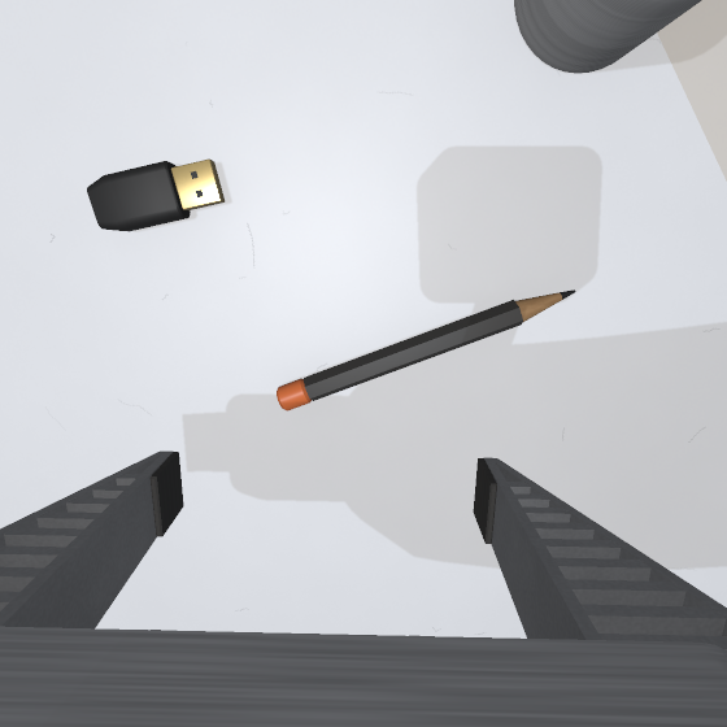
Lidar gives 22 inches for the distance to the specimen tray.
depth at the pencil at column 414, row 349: 5.9 inches
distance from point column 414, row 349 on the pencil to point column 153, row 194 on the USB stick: 3.5 inches
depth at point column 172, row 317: 6.2 inches
